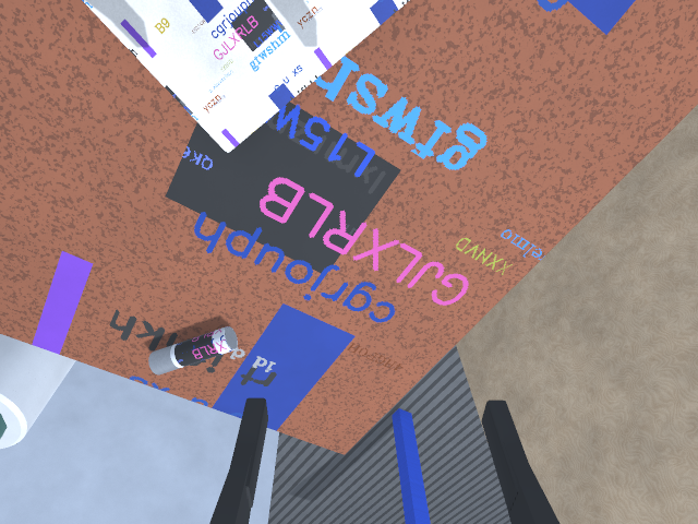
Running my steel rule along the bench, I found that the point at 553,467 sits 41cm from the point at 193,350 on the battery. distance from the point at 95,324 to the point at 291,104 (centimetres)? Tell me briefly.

22cm

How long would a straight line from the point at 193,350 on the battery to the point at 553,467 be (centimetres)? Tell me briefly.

Straight line: 41cm.

